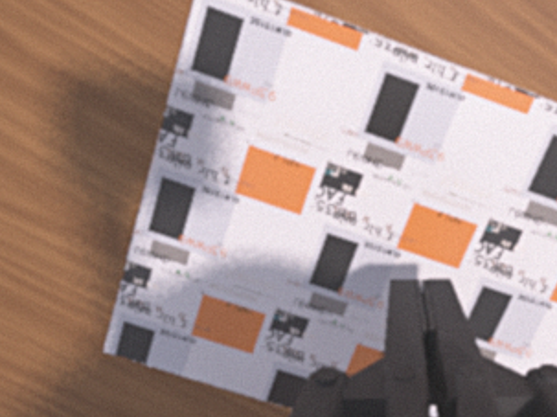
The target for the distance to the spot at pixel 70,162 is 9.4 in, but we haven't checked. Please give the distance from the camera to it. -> ~8.2 in
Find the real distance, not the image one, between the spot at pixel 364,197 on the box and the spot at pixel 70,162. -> ~4.4 in
